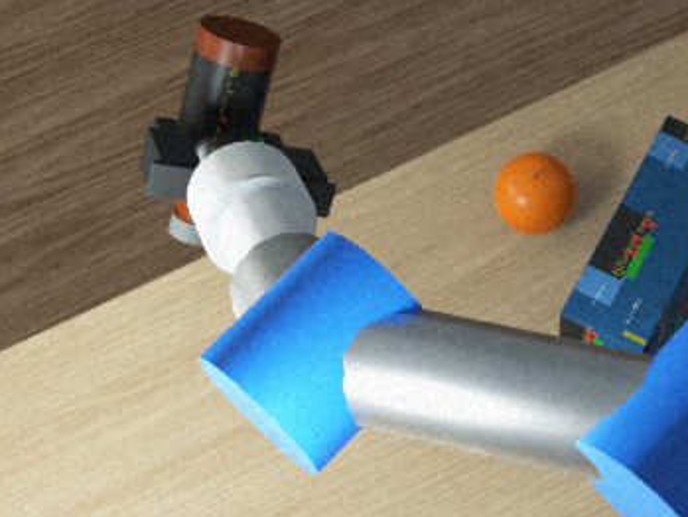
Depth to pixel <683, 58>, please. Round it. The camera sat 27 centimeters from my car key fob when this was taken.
141 centimeters.
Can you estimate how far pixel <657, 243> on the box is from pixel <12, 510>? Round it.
54 centimeters.
